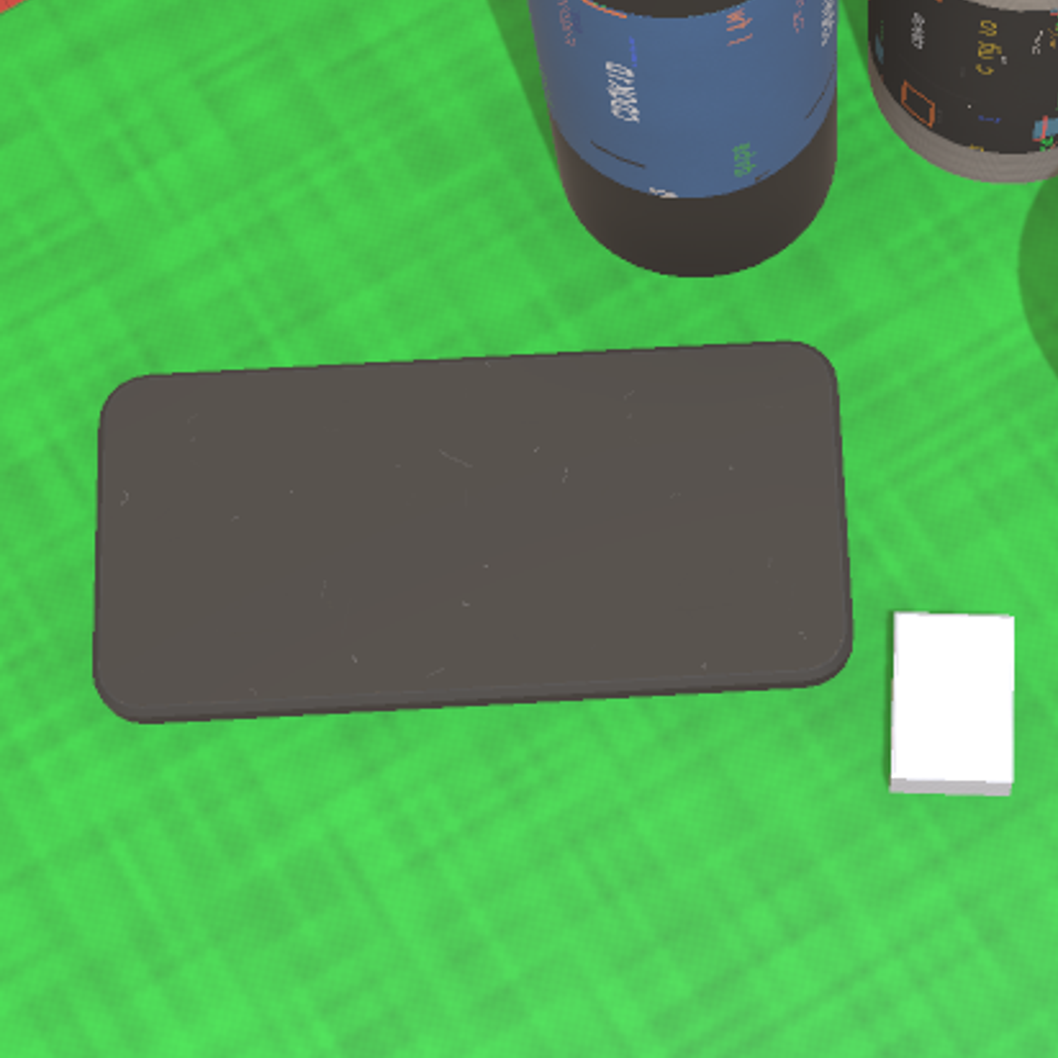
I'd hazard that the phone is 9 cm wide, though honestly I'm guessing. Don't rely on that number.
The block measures 2 cm across.
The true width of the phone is 7 cm.
